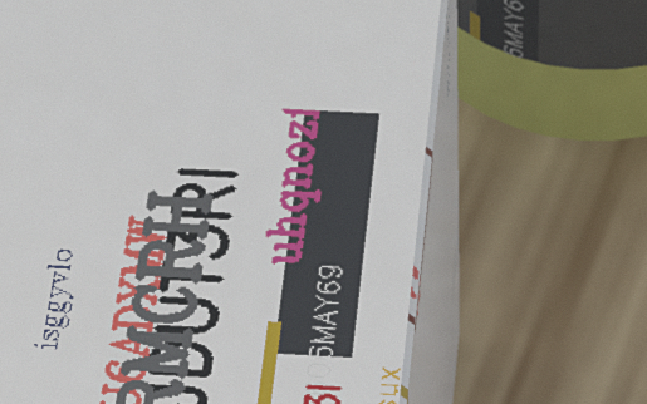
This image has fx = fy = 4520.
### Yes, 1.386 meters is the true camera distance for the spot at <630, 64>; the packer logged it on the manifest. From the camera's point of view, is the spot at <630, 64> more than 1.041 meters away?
Yes.

